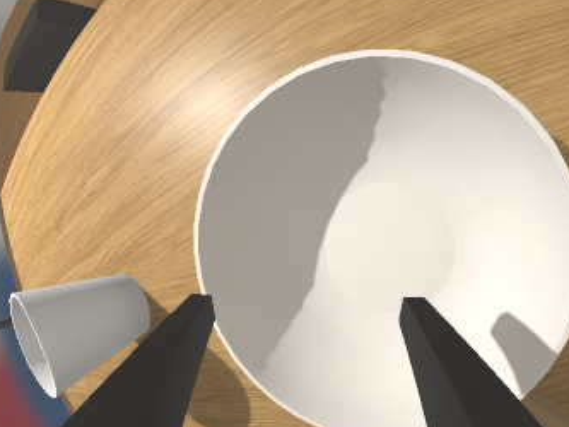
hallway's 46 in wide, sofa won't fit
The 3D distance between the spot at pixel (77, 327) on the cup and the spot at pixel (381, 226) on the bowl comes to 8.6 in.
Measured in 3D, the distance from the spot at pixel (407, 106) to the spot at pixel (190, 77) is 6.2 in.
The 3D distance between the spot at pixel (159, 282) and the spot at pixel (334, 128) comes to 7.5 in.
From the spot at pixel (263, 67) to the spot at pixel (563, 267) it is 7.4 in.
